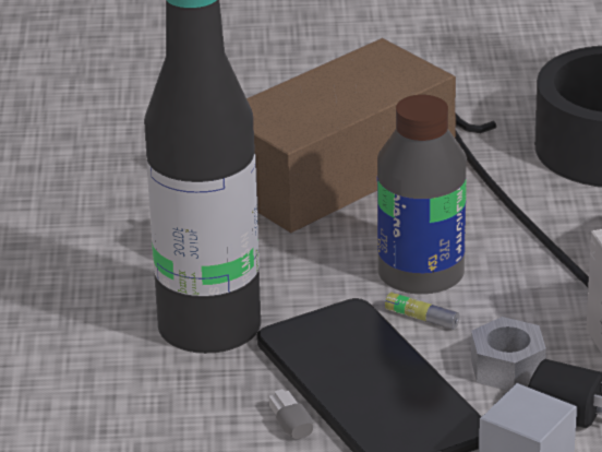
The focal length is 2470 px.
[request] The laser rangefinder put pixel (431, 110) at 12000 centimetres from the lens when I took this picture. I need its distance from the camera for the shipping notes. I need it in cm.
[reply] It looks closer to 141 centimetres, so I'd double-check that 12000 centimetres.
